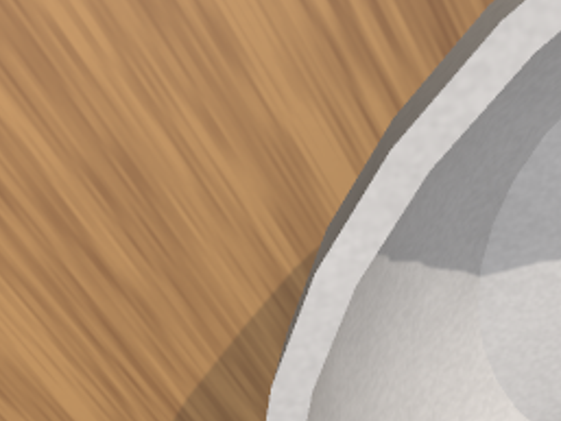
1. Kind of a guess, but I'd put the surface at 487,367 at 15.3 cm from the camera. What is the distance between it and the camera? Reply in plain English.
The distance from the camera to the surface at 487,367 is 11.2 cm.
